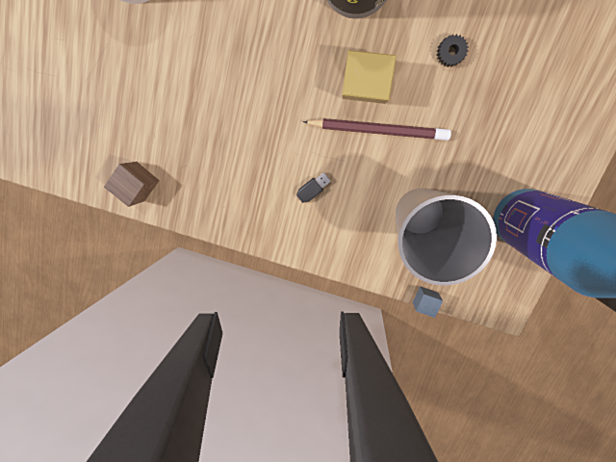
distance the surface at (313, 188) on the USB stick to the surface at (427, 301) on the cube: 0.173 metres.
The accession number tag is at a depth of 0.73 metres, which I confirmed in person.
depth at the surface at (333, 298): 1.142 metres.
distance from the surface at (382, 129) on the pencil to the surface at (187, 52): 0.214 metres.
